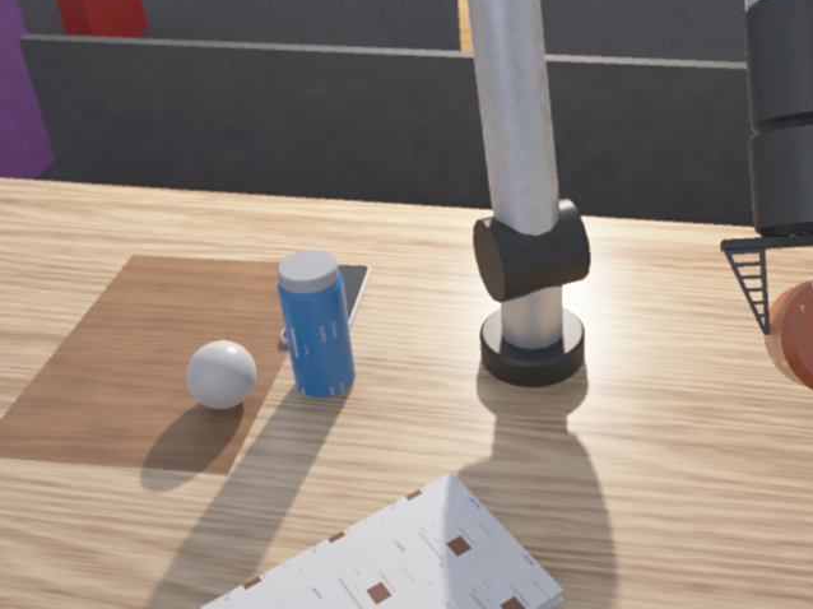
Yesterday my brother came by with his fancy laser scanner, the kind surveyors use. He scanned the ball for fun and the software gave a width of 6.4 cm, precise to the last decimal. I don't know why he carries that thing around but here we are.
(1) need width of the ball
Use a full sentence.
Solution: In reality, the ball is 6.4 cm wide.
